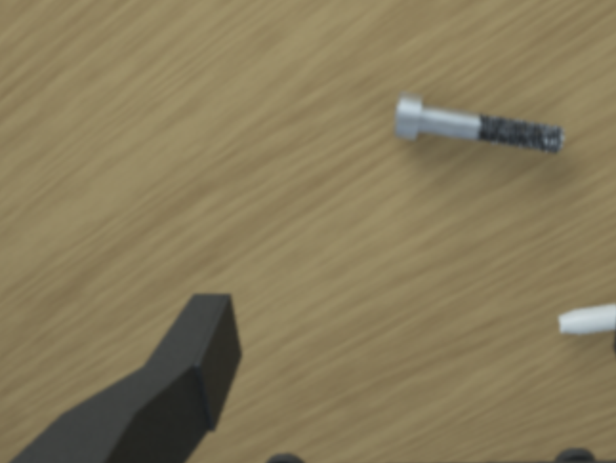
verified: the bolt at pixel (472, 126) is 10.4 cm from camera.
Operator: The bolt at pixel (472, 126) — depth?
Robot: 10.4 cm
